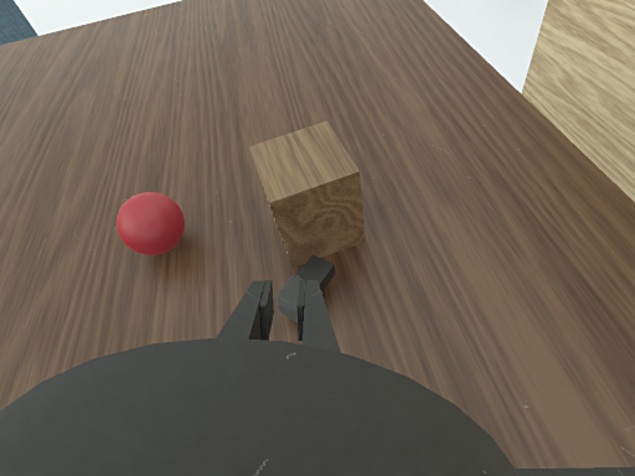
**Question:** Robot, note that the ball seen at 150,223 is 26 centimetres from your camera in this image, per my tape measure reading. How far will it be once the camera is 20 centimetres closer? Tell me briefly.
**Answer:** Going by the figure you gave, it's 6 centimetres.

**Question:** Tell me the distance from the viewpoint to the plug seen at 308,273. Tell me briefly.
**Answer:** 23.9 centimetres.

